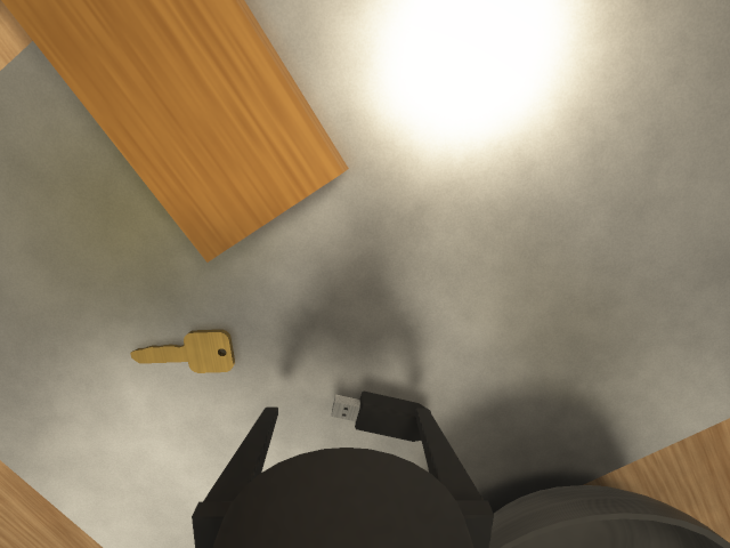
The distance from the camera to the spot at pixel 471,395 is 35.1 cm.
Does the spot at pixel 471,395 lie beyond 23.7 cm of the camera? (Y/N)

Y.

